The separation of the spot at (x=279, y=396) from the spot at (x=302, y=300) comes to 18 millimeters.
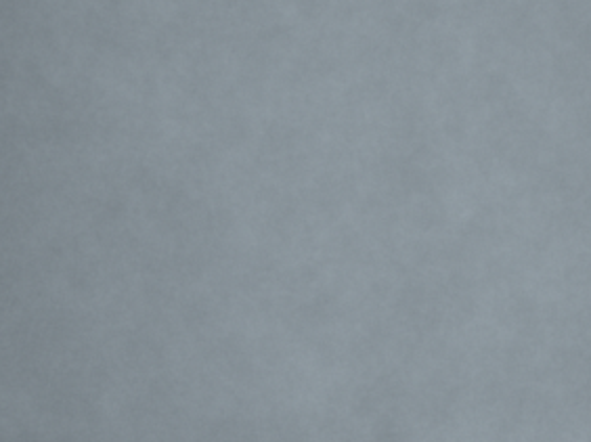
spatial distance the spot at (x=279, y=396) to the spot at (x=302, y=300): 18 millimeters.
